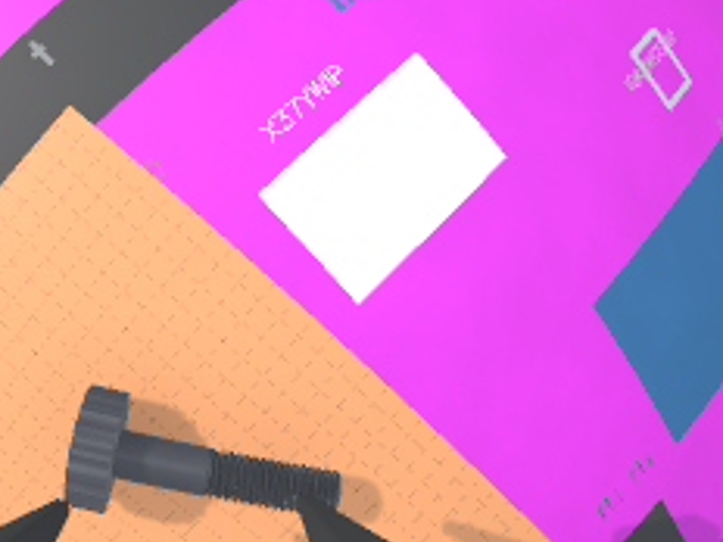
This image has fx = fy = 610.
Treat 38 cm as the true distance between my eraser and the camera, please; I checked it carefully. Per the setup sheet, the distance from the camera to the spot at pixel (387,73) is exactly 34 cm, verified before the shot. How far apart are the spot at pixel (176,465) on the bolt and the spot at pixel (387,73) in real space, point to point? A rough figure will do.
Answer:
~24 cm
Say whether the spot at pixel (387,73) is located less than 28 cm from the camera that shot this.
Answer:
no
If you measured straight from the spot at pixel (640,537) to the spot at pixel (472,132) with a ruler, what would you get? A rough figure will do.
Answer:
~31 cm
